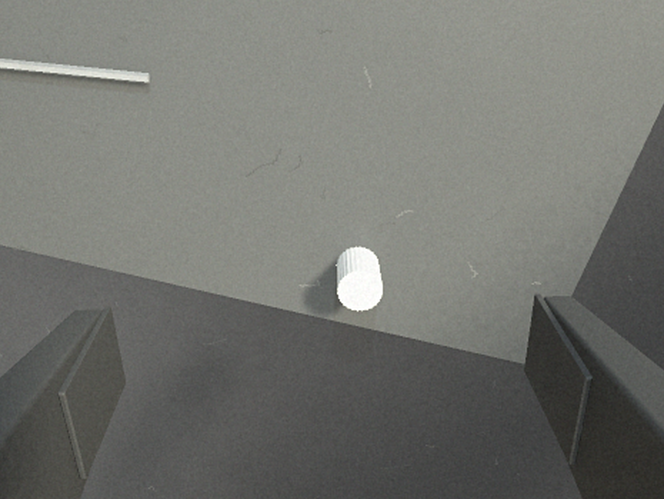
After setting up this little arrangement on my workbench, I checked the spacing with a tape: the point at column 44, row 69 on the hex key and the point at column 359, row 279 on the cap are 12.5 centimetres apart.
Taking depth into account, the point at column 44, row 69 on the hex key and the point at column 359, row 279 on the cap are 12.5 centimetres apart.
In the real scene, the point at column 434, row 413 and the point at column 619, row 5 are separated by 16.9 centimetres, point to point.
